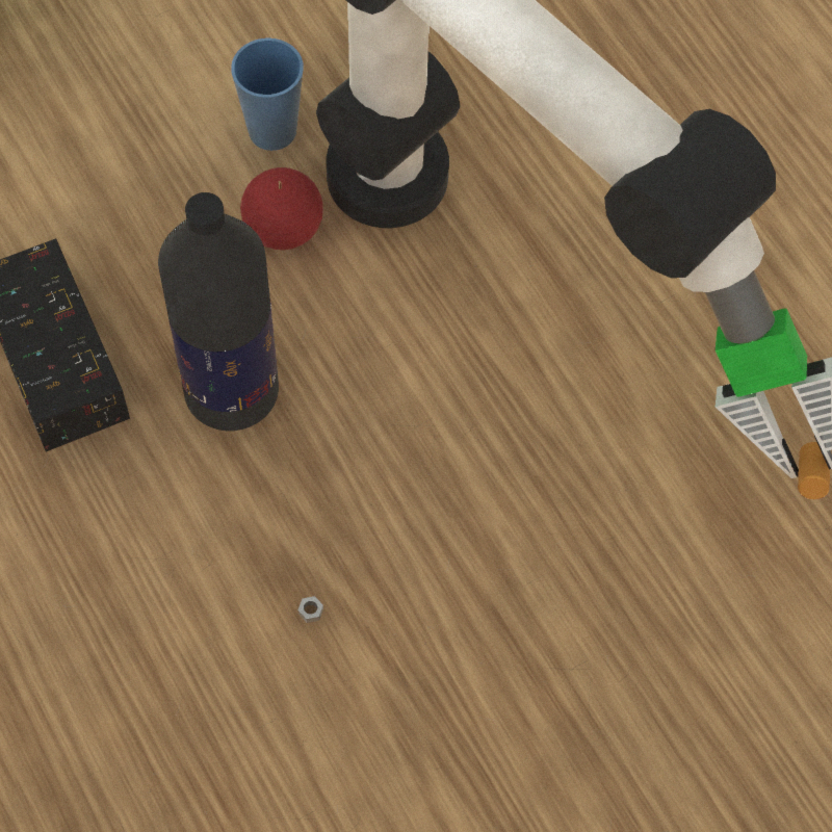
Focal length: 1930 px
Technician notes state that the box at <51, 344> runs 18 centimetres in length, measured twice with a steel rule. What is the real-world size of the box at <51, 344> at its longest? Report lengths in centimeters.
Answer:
18 centimetres.
